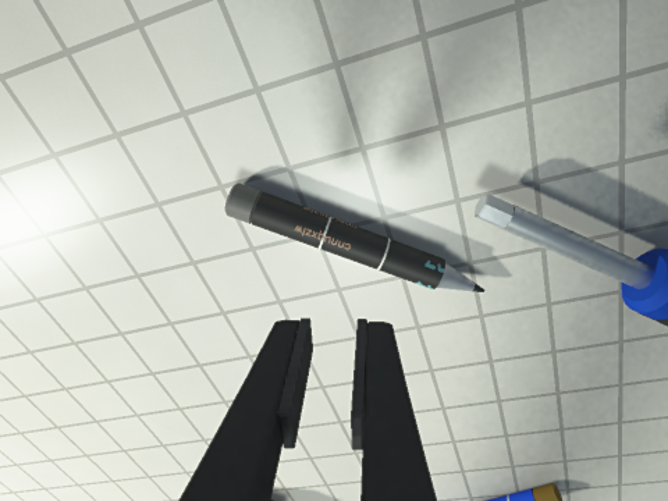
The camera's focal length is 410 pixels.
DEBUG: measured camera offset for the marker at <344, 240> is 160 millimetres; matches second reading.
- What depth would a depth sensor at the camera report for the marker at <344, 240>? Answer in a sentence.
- The marker at <344, 240> sits 160 millimetres from the camera.
